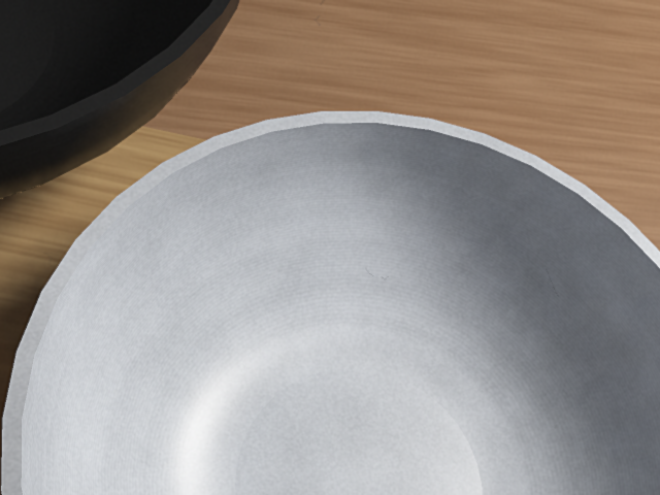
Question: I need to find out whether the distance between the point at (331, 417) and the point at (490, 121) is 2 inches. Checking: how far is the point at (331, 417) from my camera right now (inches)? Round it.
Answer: 8

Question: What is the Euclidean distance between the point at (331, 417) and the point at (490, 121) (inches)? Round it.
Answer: 4

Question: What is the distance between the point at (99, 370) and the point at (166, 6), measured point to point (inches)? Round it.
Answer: 4

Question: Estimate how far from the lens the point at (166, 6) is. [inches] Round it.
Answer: 9

